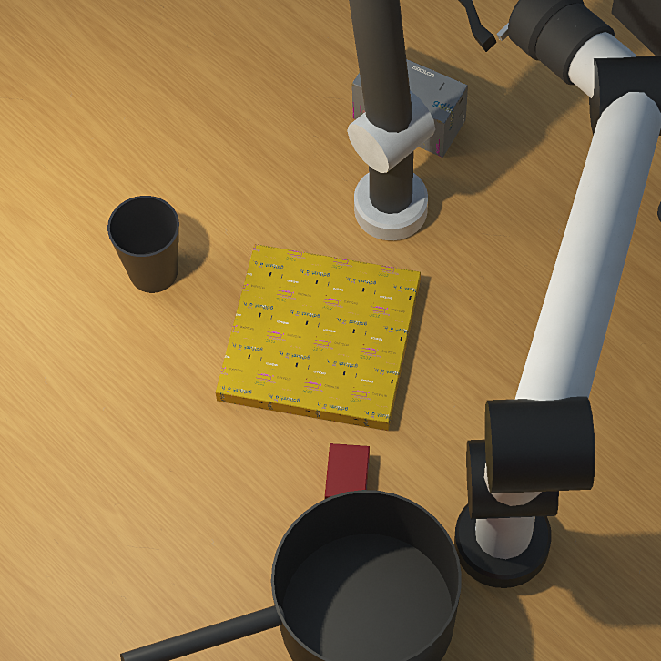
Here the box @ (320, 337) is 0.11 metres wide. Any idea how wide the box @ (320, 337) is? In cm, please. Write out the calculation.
Actual size ≈ 11.0 cm, as given
Answer: 11.0 cm
